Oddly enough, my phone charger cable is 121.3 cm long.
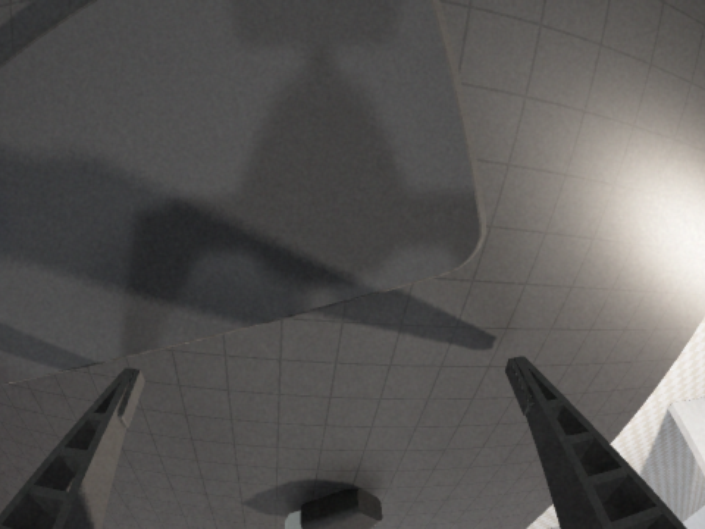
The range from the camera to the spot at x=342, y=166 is 7.2 cm.
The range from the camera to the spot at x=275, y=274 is 8.3 cm.
